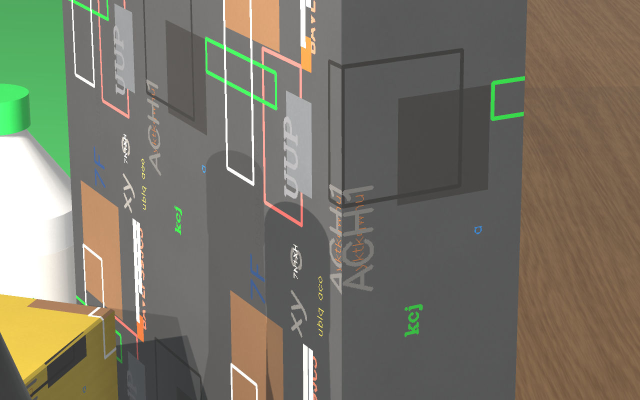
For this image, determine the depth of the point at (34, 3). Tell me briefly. 1556 mm, roughly.
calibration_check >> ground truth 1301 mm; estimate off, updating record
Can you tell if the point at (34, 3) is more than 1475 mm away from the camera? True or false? False.
